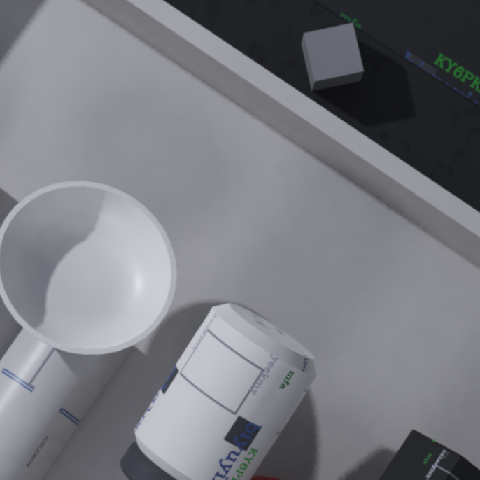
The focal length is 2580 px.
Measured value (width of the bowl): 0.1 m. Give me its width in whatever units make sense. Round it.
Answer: 0.1 m.
